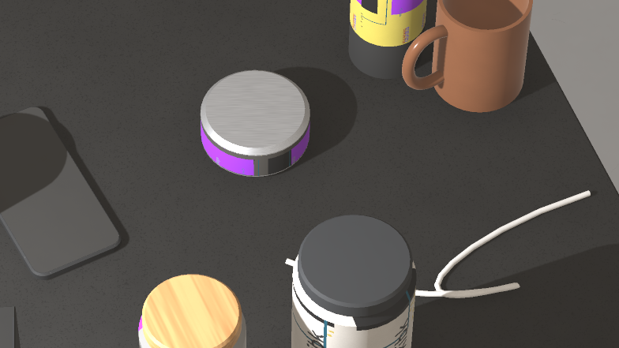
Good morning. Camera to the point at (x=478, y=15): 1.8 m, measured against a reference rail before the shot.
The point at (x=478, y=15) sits 1.8 m from the camera.
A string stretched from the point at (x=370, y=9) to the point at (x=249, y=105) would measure 0.1 m.
